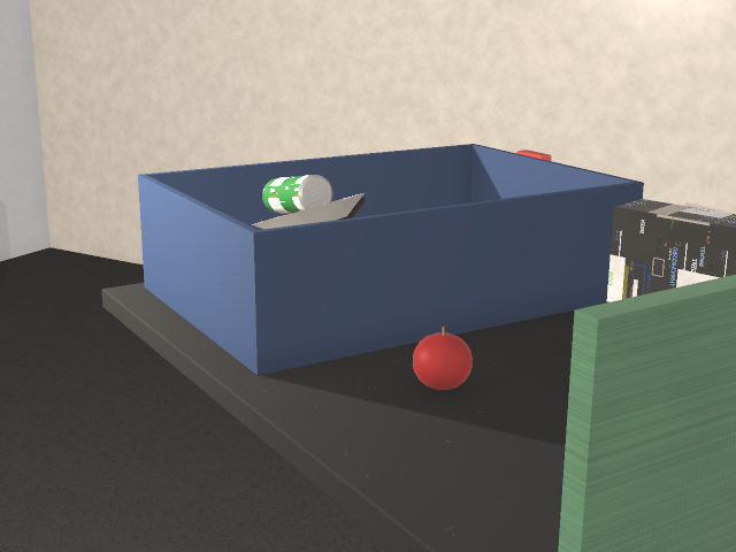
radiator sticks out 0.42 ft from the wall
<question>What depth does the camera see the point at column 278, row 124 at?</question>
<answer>14.5 ft.</answer>
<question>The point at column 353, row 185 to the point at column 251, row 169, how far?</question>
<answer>0.6 ft.</answer>
